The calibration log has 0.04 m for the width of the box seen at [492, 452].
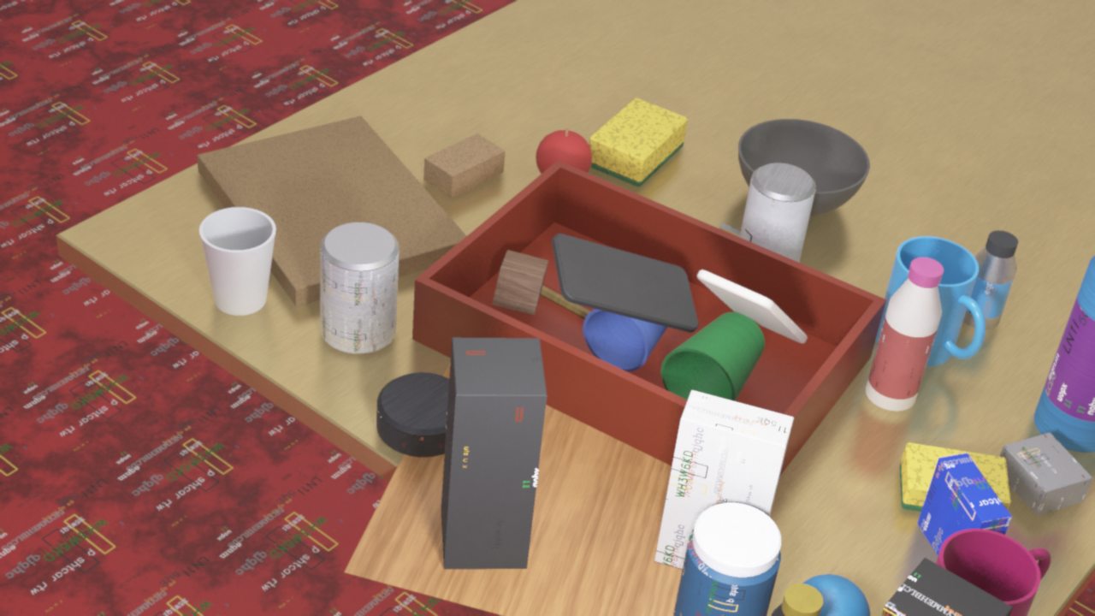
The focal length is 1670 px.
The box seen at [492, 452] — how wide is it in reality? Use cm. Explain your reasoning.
Physical size ≈ 4.0 cm (as stated)
There's nothing to calculate: the width is 4.0 cm.
